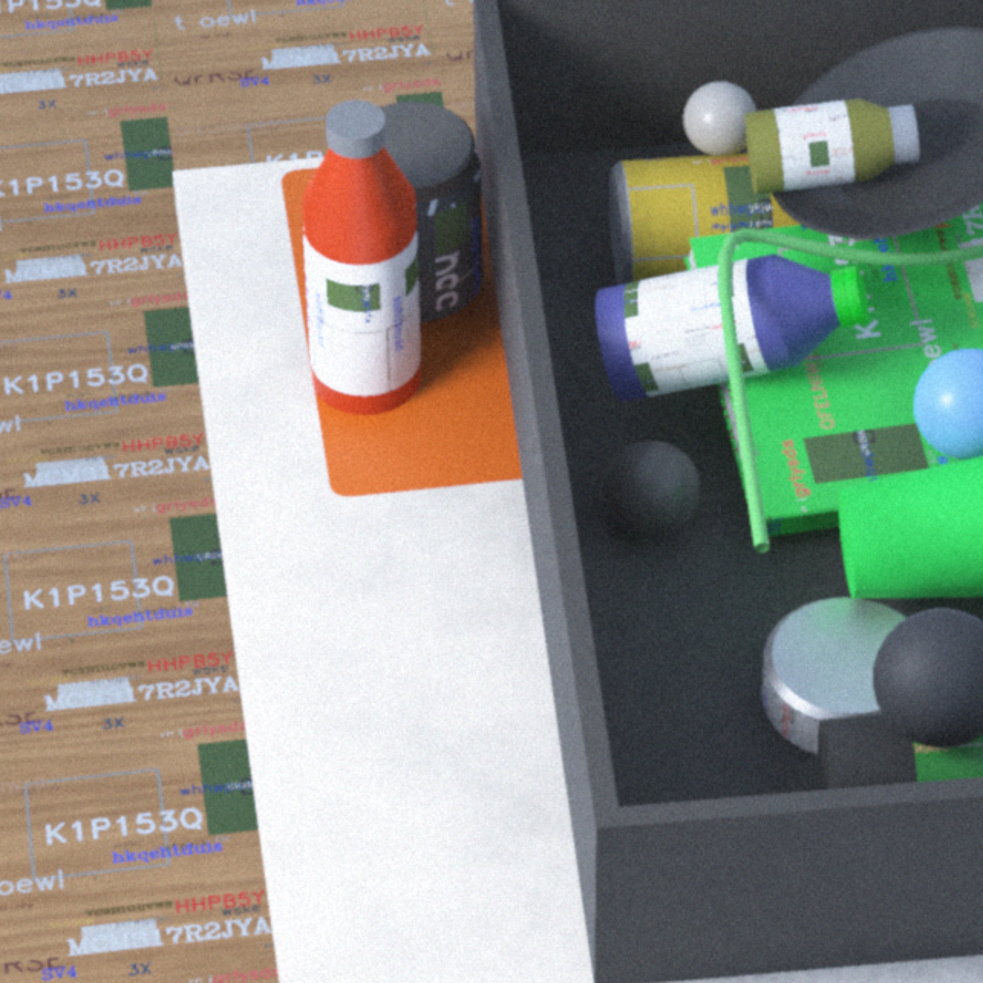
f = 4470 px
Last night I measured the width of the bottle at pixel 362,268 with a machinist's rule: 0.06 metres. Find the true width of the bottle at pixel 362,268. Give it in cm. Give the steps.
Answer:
Physical size ≈ 6.0 cm (given)
Answer: 6.0 cm
